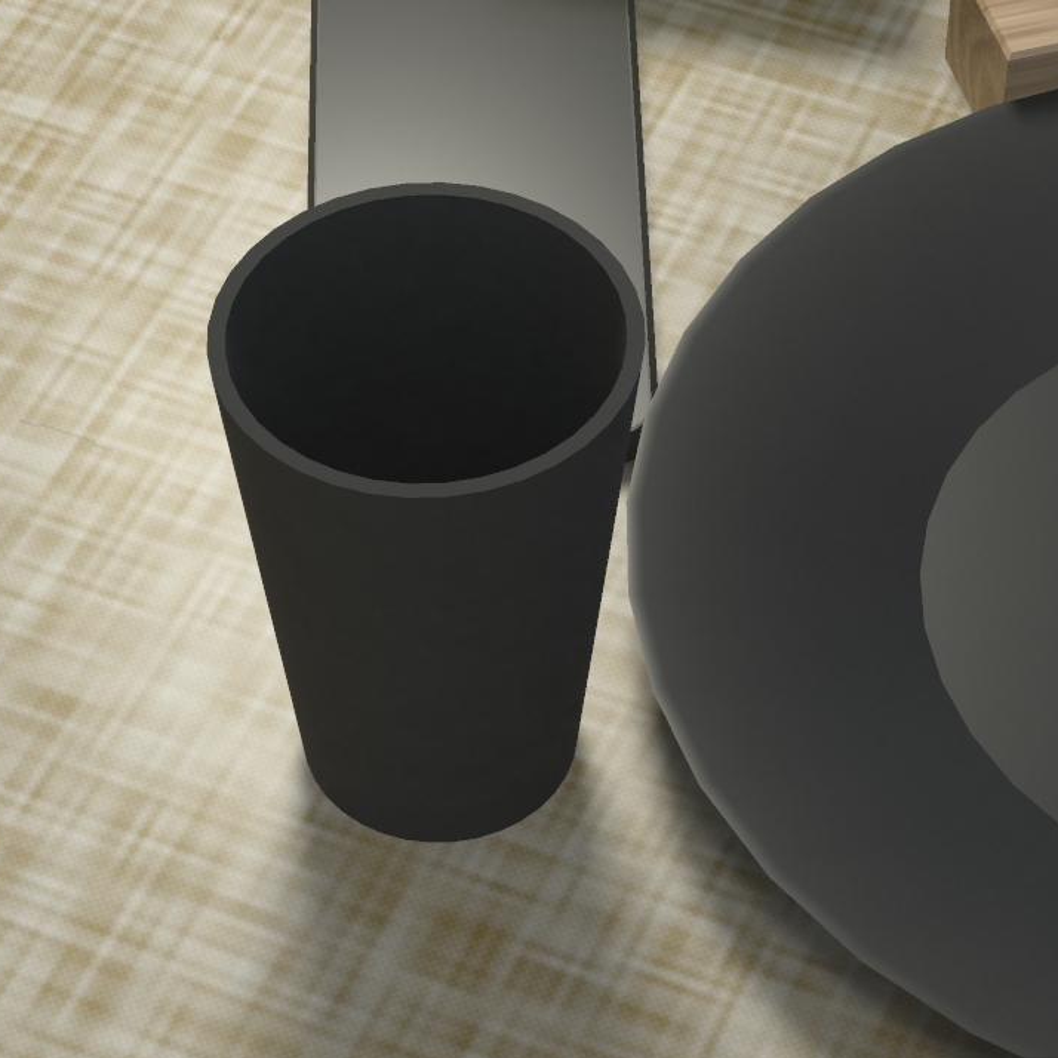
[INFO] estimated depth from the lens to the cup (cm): 64.5
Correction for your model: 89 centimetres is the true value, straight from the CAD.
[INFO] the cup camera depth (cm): 89
